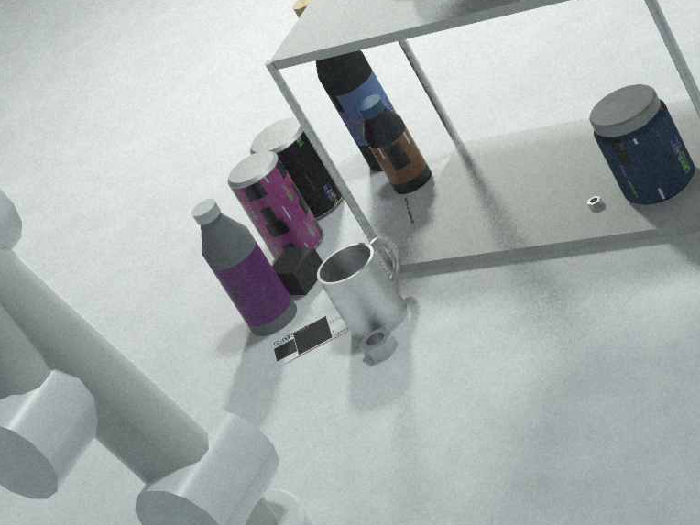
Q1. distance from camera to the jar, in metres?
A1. Maybe 1.84 m.

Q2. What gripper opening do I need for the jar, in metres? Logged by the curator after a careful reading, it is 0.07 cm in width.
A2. About 0.07 m, going by the photo. Is 0.07 cm a typo?

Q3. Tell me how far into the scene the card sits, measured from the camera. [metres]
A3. Its depth is about 2.05 m.

